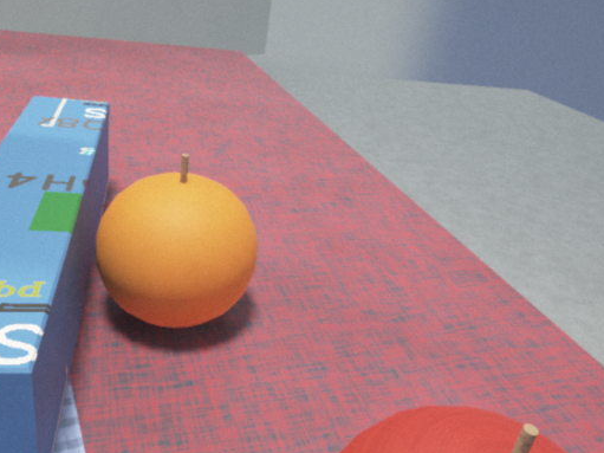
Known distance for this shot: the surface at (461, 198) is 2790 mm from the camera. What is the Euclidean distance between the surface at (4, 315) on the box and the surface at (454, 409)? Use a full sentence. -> Going straight from the surface at (4, 315) on the box to the surface at (454, 409) covers 106 mm.
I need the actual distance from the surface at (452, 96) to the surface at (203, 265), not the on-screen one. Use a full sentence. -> From the surface at (452, 96) to the surface at (203, 265) it is 5006 mm.
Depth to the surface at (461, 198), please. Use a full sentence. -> The z-distance from the camera to the surface at (461, 198) is 2790 mm.
